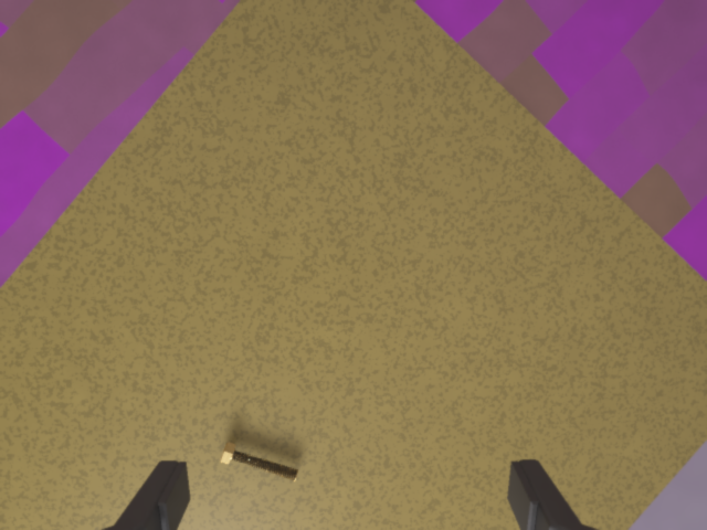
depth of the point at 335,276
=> 23.2 cm
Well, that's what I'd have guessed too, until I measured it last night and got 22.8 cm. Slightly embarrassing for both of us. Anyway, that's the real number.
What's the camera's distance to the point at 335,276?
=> 22.8 cm
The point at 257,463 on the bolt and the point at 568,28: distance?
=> 26 cm
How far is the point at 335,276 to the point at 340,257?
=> 1 cm
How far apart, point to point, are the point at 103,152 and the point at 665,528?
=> 71.9 cm
